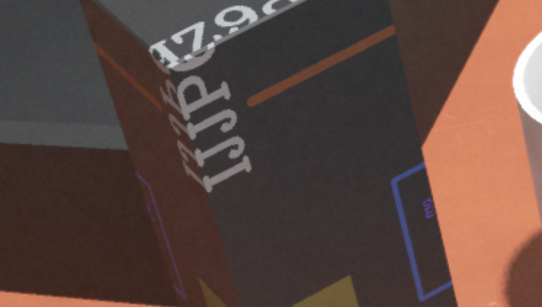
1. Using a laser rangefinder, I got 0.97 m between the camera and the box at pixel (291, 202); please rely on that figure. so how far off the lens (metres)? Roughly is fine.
0.97 m.
